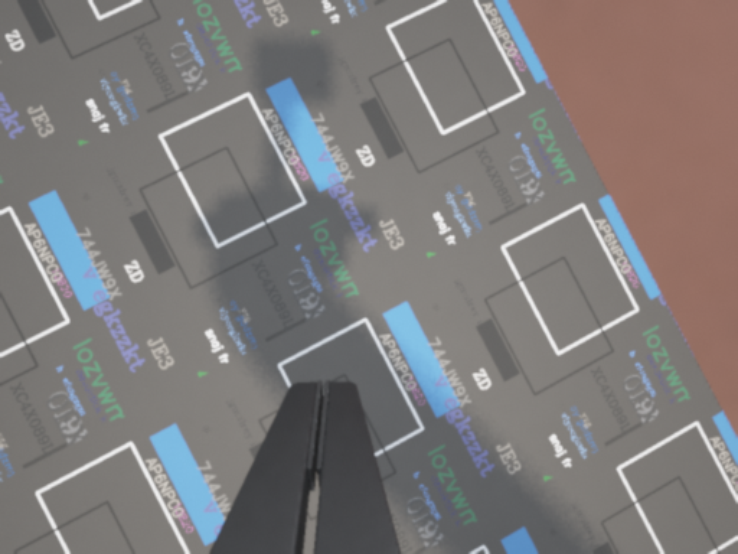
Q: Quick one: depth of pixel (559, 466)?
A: Pixel (559, 466) sits 0.302 m from the camera.
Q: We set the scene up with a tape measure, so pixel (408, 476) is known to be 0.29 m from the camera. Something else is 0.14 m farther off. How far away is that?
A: That would be 0.43 m.
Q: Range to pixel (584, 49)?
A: Pixel (584, 49) sits 0.616 m from the camera.
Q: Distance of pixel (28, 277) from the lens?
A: Pixel (28, 277) sits 0.281 m from the camera.
